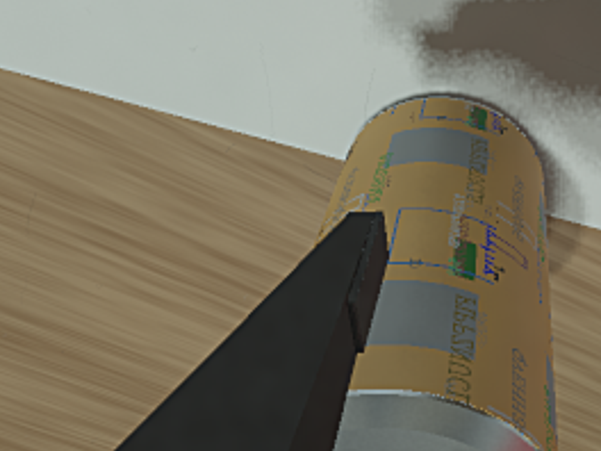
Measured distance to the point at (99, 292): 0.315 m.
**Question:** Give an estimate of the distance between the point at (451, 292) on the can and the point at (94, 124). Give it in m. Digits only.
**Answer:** 0.153

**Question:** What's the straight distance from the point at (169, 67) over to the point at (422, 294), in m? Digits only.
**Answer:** 0.127

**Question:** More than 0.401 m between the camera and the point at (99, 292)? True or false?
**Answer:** False

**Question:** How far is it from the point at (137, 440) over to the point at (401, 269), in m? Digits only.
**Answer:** 0.082

